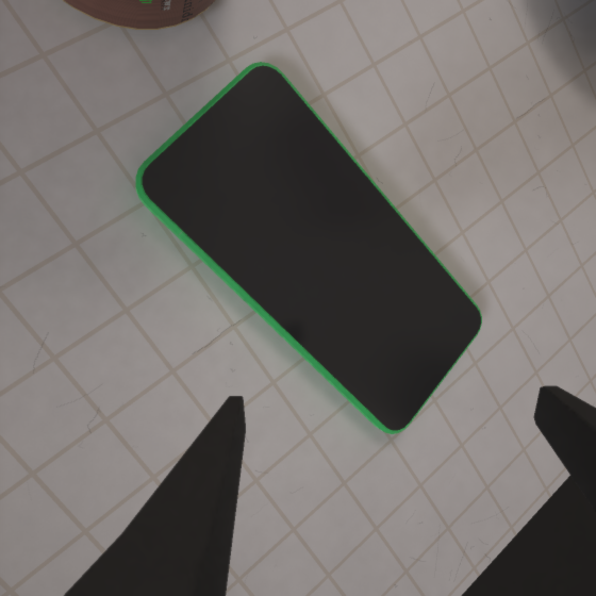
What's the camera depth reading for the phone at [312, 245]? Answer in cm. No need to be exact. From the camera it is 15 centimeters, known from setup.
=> According to the information above, 15 centimeters.
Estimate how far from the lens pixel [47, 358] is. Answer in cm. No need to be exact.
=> That's 13 centimeters.
